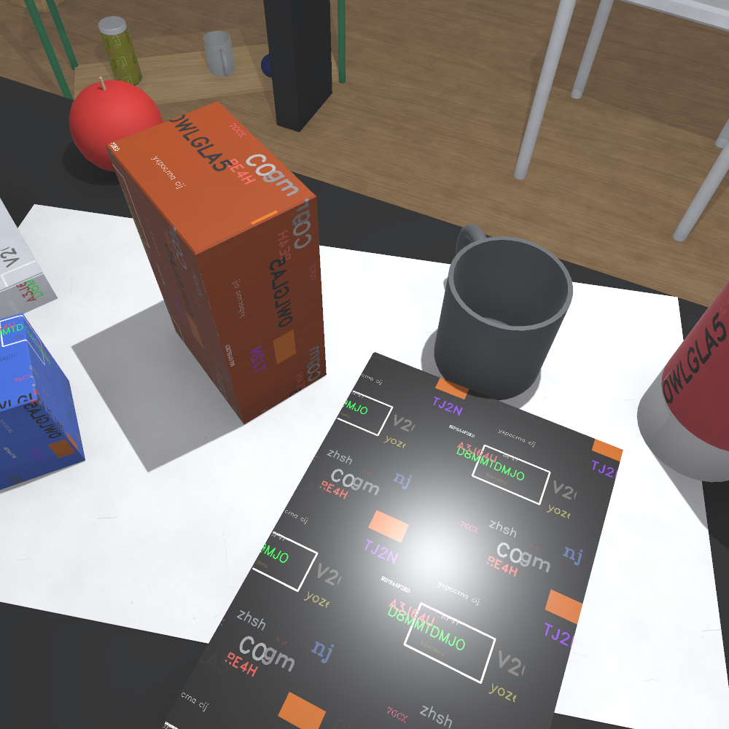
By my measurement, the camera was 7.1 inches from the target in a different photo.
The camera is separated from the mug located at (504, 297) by 17.4 inches.
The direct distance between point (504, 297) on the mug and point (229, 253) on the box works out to 8.6 inches.
